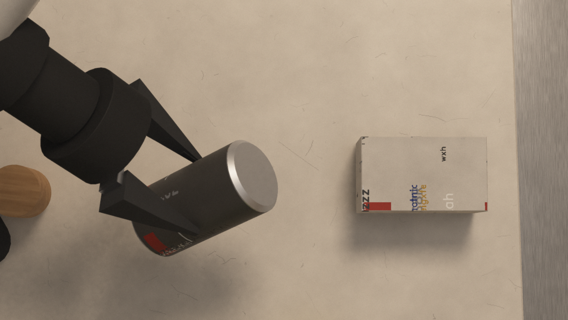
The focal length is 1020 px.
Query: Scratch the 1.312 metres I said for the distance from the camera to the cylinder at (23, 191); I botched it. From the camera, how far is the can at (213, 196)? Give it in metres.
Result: ~0.85 metres.
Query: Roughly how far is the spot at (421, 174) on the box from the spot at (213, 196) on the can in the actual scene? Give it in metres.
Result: ~0.223 metres.
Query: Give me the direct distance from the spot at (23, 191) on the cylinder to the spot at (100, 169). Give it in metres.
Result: ~0.225 metres.
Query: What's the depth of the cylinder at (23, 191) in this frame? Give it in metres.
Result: ~0.989 metres.
